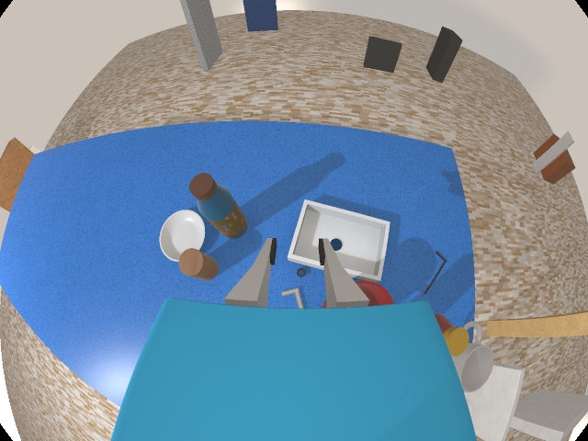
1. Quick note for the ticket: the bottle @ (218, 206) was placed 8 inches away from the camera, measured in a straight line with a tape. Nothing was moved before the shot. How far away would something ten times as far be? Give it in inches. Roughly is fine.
80 inches
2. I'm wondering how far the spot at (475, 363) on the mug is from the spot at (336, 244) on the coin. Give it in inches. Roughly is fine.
10 inches
